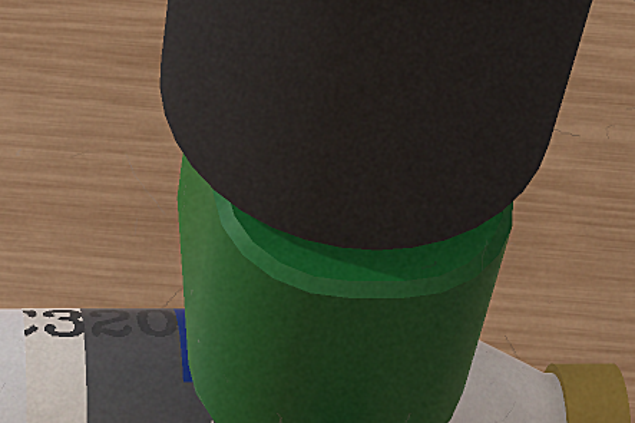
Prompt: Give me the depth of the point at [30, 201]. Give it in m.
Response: Around 0.717 metres.

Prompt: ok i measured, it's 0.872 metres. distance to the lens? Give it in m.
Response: 0.872 metres.

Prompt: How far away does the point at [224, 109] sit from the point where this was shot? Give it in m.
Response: Around 0.539 metres.

